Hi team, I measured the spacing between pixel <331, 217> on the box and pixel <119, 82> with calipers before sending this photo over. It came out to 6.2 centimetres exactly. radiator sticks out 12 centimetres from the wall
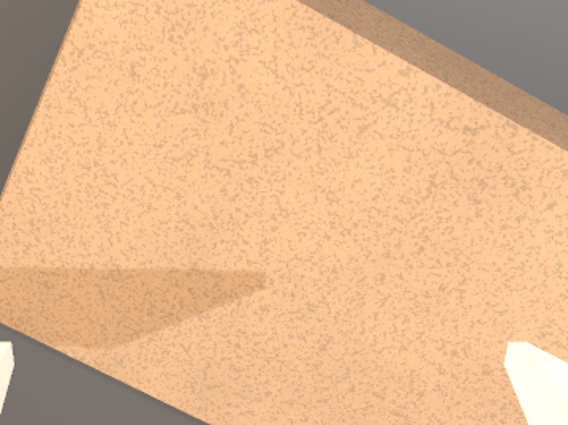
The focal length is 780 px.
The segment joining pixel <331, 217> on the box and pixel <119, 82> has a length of 6.2 centimetres.
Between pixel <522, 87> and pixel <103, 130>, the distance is 11.1 centimetres.
